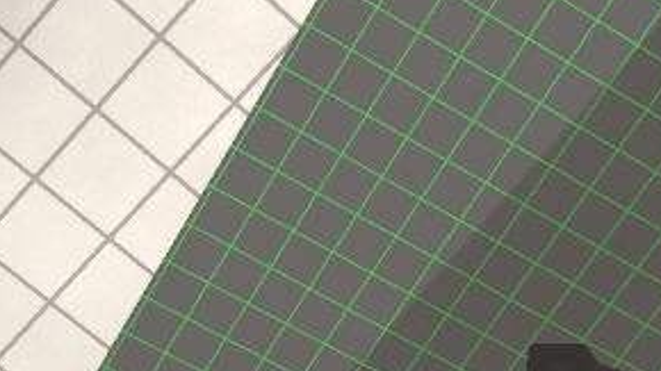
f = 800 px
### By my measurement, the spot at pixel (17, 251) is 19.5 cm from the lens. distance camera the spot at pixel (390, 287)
20.7 cm

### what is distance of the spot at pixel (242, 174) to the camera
19.3 cm

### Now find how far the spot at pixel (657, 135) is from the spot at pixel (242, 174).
9.9 cm

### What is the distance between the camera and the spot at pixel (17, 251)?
19.5 cm

